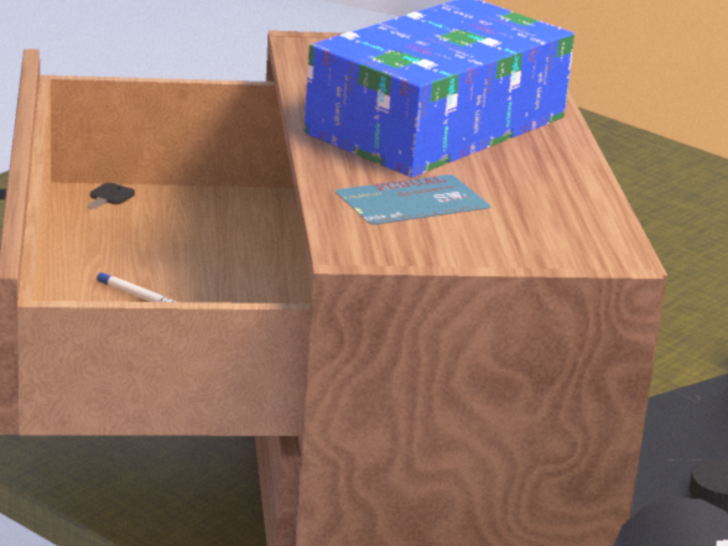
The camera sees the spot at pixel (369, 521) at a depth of 4.1 feet.
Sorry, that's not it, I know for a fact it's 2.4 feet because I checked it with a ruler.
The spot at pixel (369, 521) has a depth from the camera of 2.4 feet.
